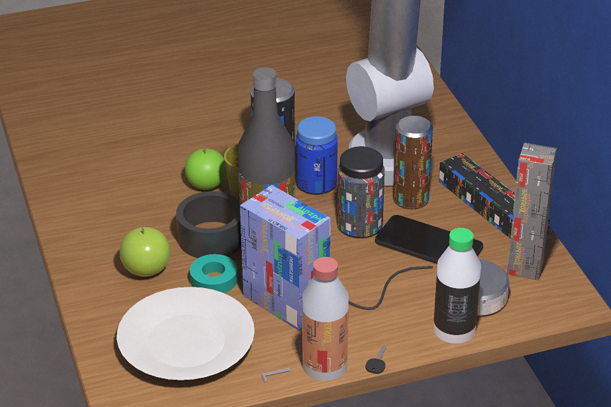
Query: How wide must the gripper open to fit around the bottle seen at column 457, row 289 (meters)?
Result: 0.06m.
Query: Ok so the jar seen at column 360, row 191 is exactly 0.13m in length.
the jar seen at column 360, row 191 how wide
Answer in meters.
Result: 0.06m.
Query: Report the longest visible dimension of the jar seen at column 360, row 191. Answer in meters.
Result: 0.13m.
